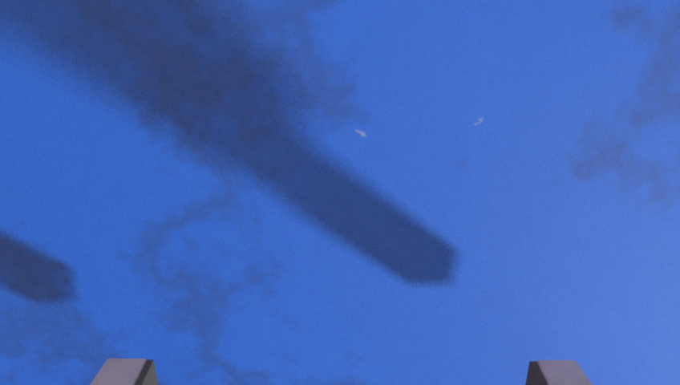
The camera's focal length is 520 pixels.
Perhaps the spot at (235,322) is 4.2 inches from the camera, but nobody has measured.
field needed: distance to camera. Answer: about 5.6 inches
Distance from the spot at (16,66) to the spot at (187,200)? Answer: about 1.8 inches
